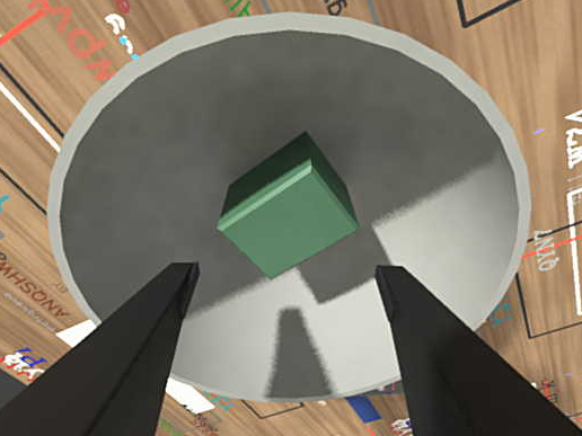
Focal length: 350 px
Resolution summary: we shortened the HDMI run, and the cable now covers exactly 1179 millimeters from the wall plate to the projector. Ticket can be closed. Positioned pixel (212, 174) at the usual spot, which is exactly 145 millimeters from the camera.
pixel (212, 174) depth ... 145 millimeters
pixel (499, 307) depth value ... 198 millimeters
